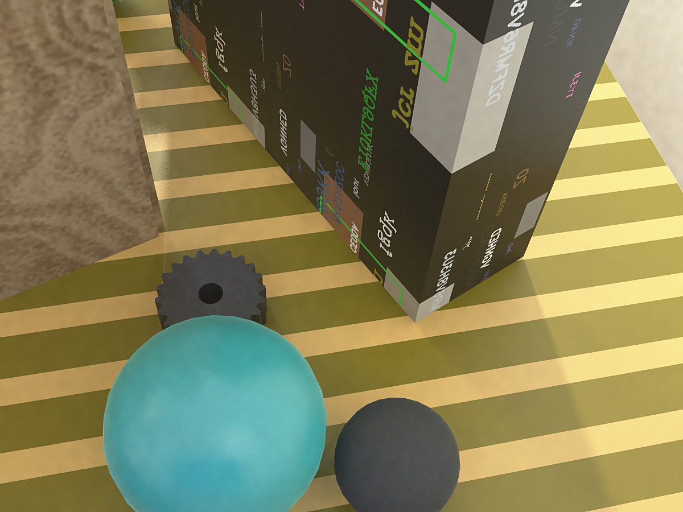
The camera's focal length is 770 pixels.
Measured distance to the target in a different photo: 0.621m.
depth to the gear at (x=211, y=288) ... 0.288m
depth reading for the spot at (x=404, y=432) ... 0.23m
